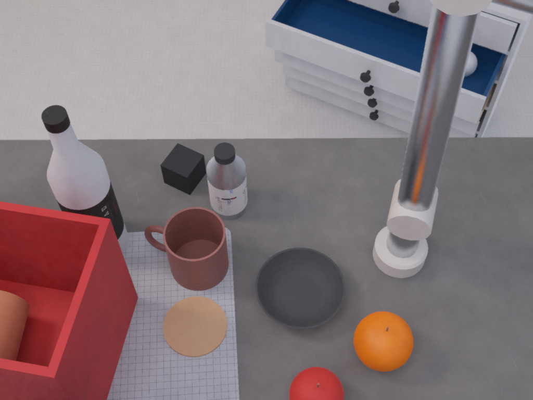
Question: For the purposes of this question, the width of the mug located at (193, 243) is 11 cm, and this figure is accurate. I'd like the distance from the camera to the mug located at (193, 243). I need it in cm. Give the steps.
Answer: Actual size: about 11.0 cm (given)
Edge pixels: (169, 262), (225, 234)
Size in pixels = sqrt((225 - 169)^2 + (262 - 234)^2) = 63 px
Focal length: about 730 px
Depth = focal length * actual size / size in pixels = 730 * 11.0 / 63 = 127.5 cm
